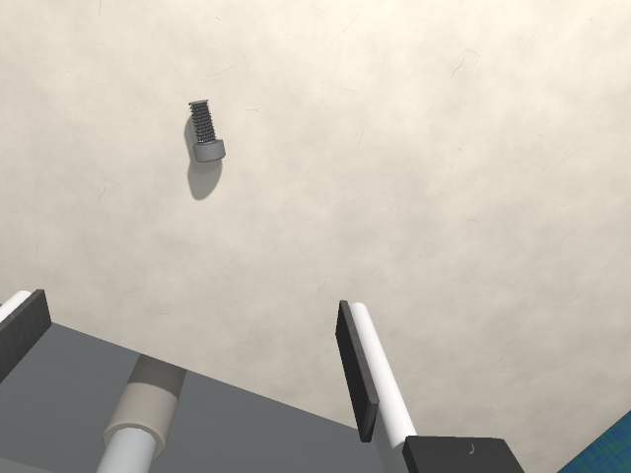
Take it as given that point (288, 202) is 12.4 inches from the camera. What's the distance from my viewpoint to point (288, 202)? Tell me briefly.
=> The camera is separated from point (288, 202) by 12.4 inches.
